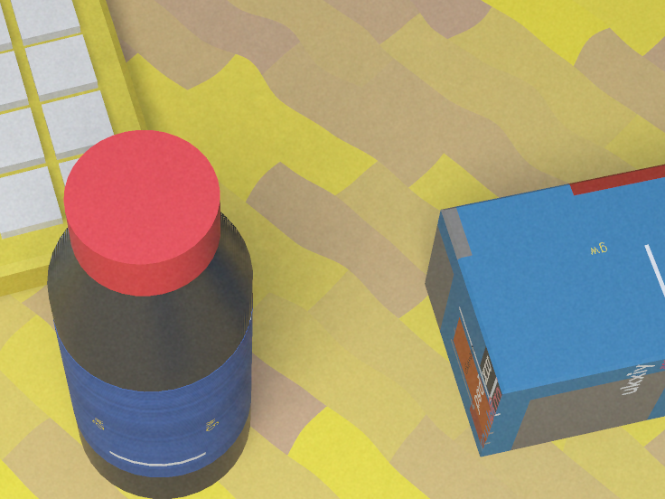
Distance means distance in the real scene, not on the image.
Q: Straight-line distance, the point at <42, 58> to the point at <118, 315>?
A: Somewhere around 5.4 in.
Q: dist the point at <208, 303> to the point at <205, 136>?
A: Around 5.1 in, point to point.
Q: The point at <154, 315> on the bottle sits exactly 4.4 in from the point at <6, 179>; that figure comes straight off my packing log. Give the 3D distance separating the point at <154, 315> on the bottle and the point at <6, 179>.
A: I get 4.4 in.
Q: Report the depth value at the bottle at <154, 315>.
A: 12.6 in.
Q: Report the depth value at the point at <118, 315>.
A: 12.7 in from the camera.
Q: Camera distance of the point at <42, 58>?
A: The depth is 17.2 in.
